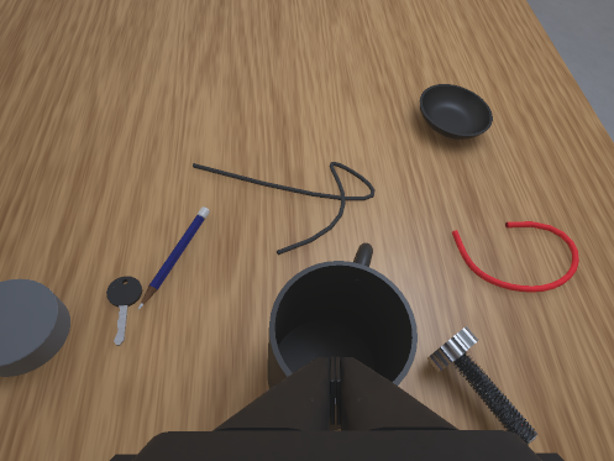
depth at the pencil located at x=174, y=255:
332 mm.
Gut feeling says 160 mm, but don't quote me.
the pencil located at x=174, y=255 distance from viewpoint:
332 mm.
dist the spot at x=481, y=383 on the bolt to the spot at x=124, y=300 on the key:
265 mm.
